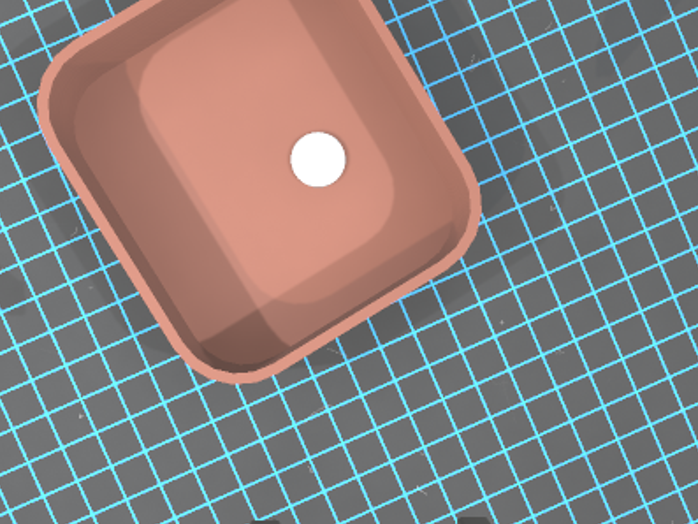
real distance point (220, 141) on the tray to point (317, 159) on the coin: 4.6 centimeters
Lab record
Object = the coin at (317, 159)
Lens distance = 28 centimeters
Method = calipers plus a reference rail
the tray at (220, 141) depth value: 27.9 centimeters
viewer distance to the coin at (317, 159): 28 centimeters
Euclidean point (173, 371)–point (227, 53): 14 centimeters
